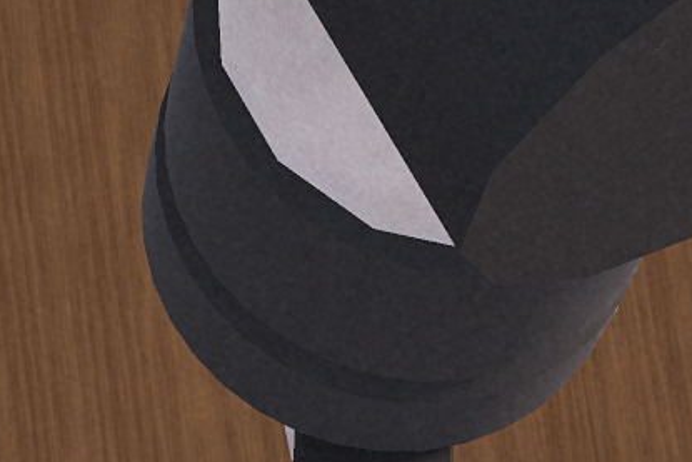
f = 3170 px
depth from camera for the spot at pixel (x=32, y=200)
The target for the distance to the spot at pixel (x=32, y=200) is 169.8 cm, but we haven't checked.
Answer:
Approximately 167.5 cm.
